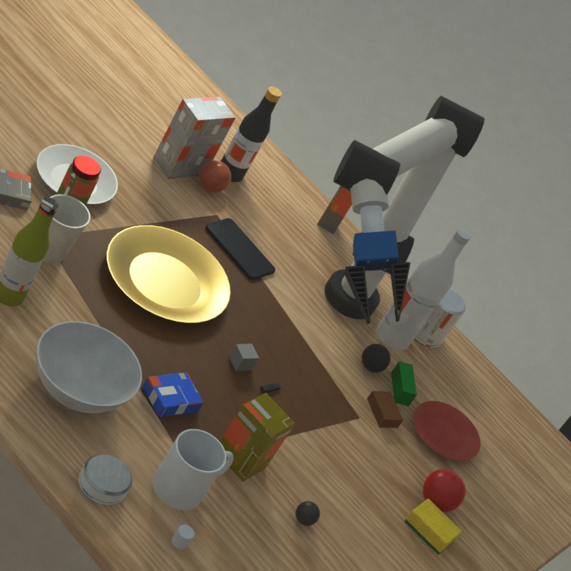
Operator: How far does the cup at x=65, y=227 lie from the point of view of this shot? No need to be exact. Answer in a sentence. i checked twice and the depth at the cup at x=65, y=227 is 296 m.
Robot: Roughly 296 centimeters. The 296 m figure must have the wrong number or unit.
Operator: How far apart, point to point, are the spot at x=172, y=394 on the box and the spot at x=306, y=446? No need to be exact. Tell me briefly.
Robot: roughly 28 centimeters
